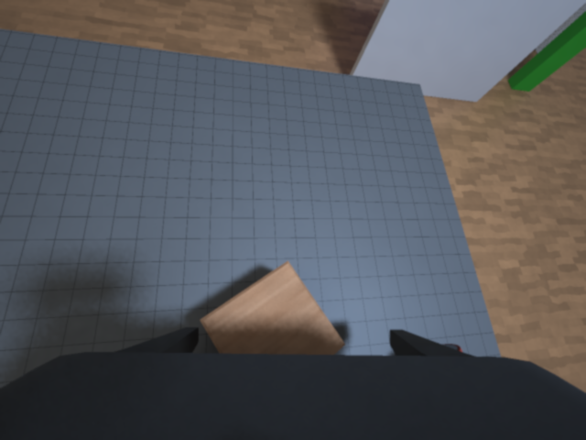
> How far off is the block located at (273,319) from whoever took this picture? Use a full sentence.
Seen from the camera, the block located at (273,319) lies at a depth of 142 millimeters.
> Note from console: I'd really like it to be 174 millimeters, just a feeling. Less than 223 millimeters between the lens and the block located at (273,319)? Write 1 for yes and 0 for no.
1
